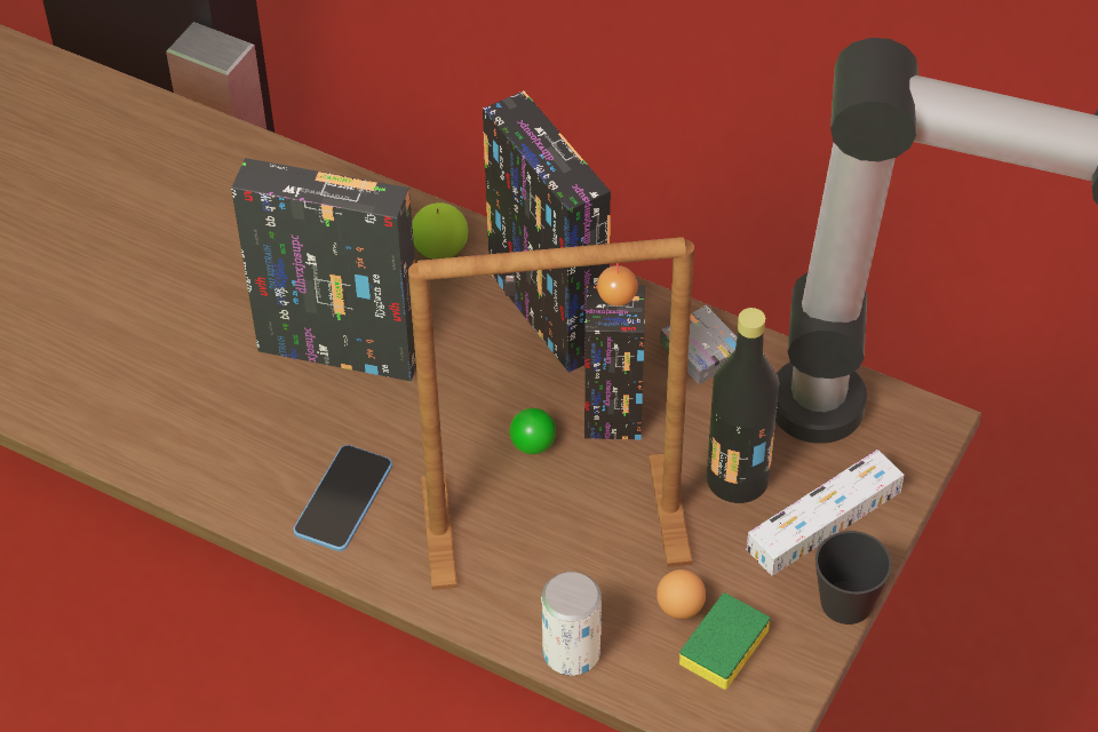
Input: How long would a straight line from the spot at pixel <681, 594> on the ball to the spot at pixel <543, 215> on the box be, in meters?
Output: 0.48 meters
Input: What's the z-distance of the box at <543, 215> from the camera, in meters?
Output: 2.81 meters
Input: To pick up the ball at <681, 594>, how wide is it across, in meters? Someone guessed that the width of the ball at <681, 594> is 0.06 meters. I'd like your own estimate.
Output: 0.05 meters
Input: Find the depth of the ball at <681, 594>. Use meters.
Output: 2.7 meters
